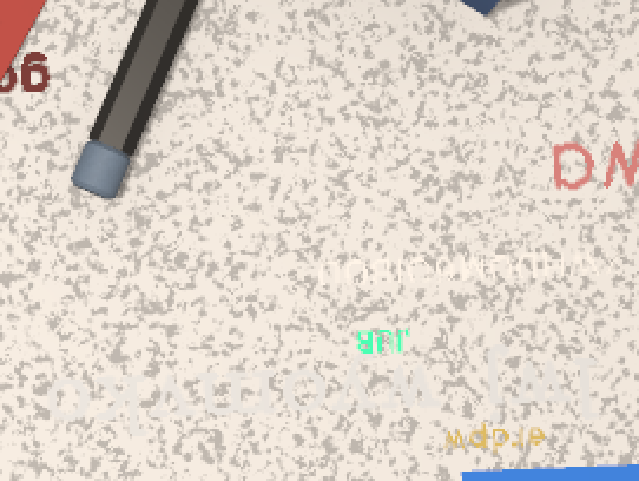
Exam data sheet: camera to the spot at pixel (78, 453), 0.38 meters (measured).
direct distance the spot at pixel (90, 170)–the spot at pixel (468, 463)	0.073 meters
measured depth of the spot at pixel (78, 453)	0.38 meters
